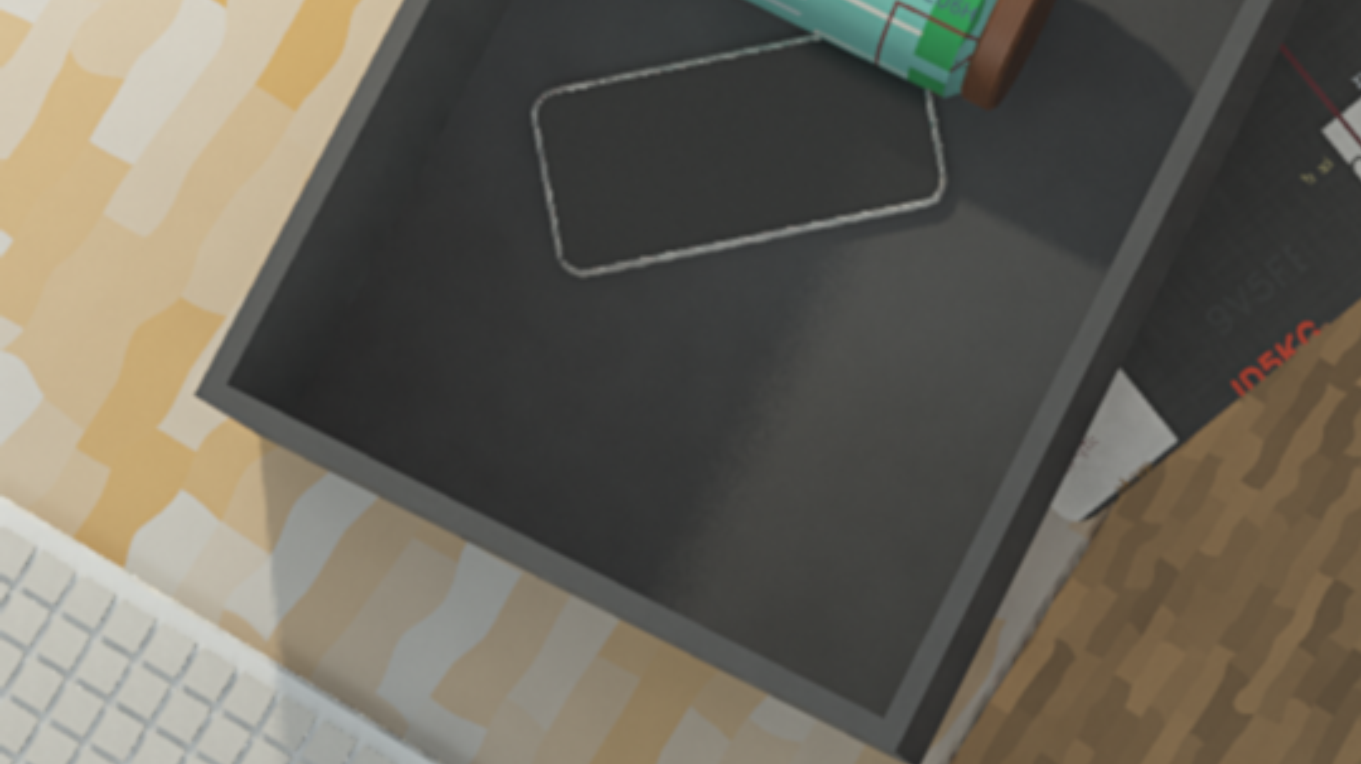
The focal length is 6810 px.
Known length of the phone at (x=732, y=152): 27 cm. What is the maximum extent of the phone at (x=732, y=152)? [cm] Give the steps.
Real size = 27.0 cm (as stated)
No estimate is needed, so the answer is 27.0 cm.
